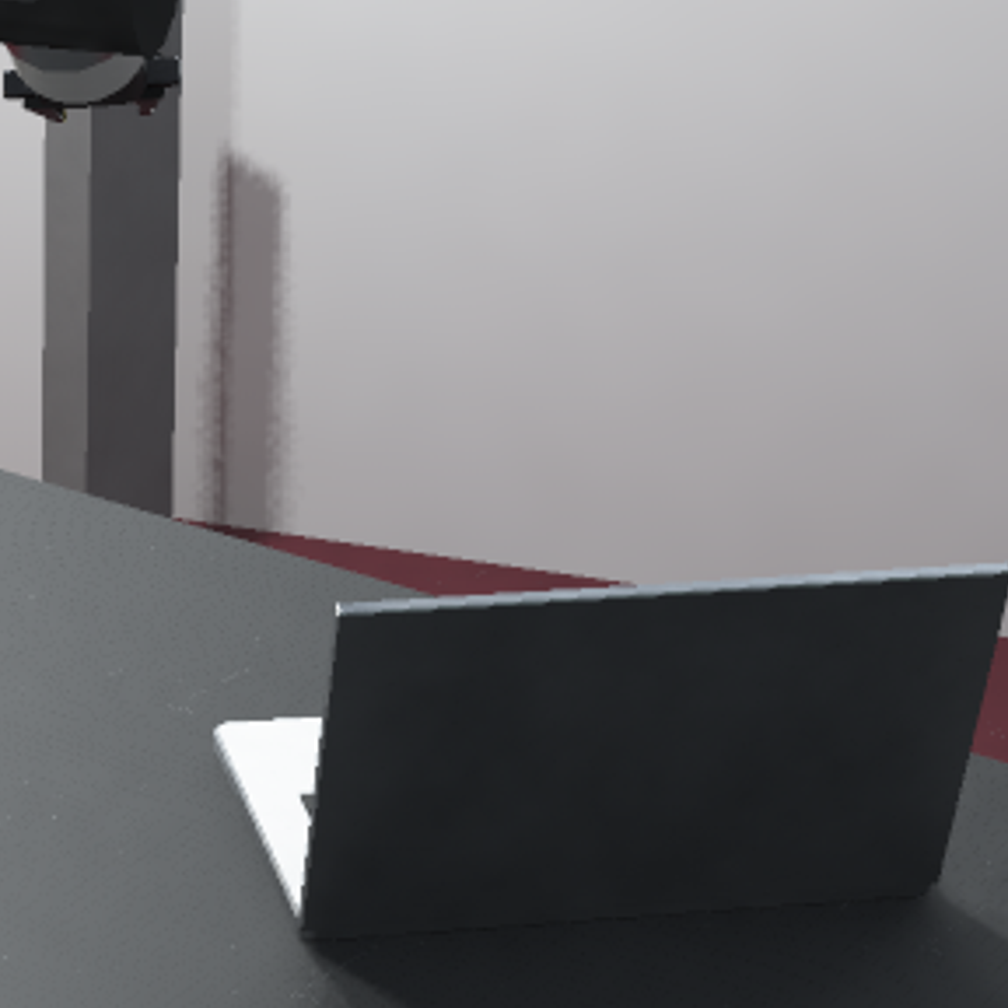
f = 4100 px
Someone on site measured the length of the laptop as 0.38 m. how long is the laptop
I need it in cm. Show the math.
Real size ~ 38.0 cm (as stated)
So the length is 38.0 cm.
